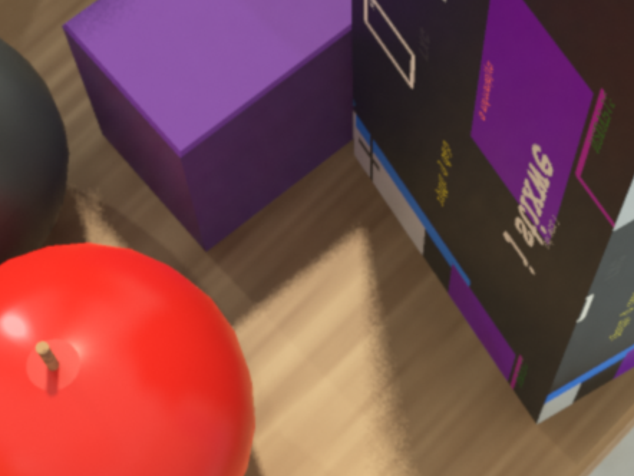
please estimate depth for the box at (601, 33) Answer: 20.4 centimetres.
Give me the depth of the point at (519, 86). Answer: 24.2 centimetres.
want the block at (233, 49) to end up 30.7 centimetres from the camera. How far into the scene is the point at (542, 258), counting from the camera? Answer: 27.6 centimetres.
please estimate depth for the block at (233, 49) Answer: 32.2 centimetres.
